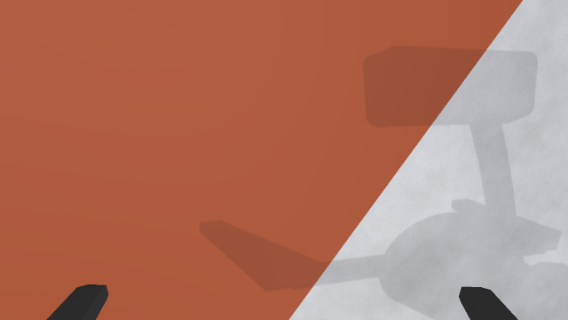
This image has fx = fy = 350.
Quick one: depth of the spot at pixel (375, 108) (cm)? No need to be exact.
17
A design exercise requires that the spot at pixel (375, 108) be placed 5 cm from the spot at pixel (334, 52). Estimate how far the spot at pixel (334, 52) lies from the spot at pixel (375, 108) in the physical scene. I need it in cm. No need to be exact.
3
